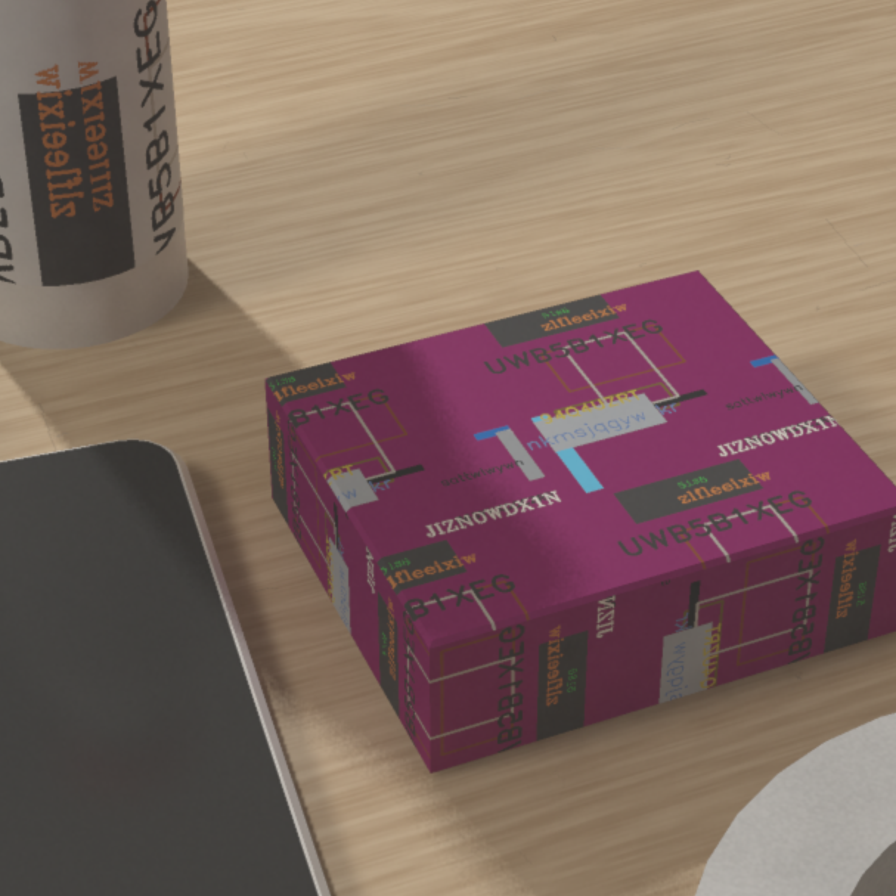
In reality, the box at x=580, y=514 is 9 cm wide.
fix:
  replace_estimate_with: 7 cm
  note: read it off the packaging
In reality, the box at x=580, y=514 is 7 cm wide.
